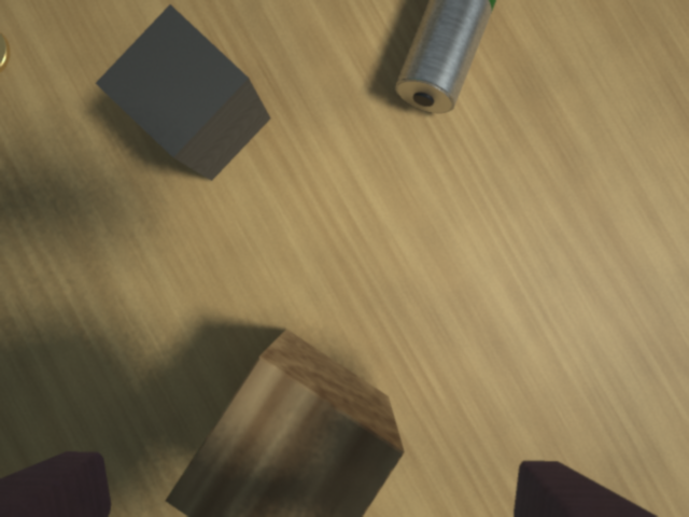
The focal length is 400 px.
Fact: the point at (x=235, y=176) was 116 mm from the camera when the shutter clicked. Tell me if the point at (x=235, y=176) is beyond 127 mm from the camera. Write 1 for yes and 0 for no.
0
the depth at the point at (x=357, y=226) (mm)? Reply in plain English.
It's 115 mm away.
